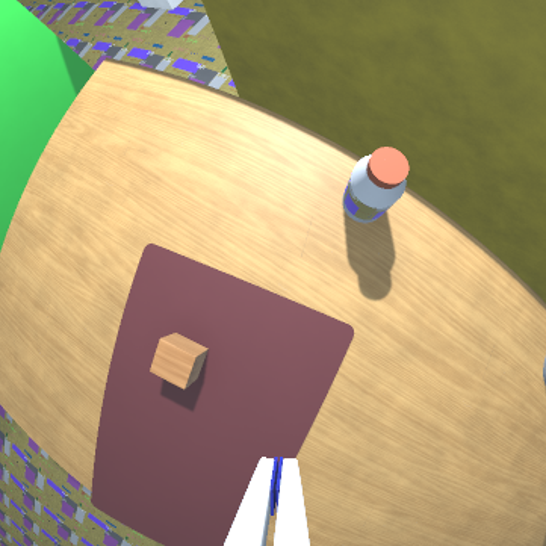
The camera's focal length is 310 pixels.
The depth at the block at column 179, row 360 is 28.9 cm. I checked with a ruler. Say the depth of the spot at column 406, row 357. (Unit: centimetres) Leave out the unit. 30.6
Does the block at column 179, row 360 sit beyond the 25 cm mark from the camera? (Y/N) Y
